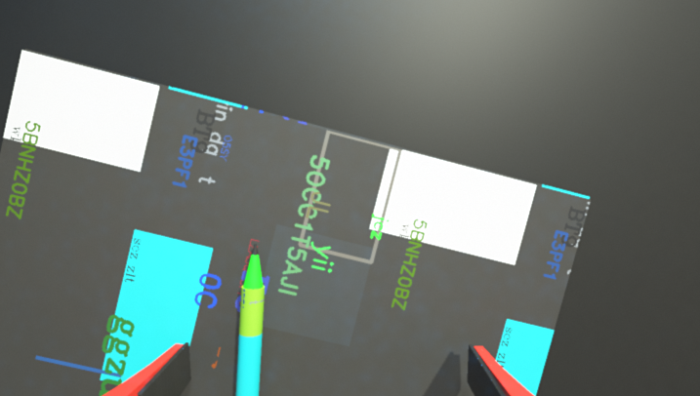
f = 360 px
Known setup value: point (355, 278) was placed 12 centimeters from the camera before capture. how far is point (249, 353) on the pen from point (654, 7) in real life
18.7 centimeters
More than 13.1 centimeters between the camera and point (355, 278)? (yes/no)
no
